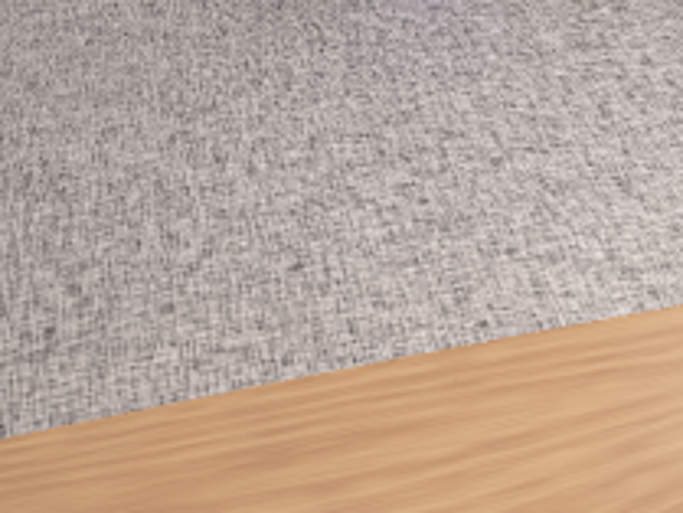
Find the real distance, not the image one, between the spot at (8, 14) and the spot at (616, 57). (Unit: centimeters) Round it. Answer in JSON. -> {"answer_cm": 182}
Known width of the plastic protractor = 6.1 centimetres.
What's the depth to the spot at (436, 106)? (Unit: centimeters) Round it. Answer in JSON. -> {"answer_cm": 165}
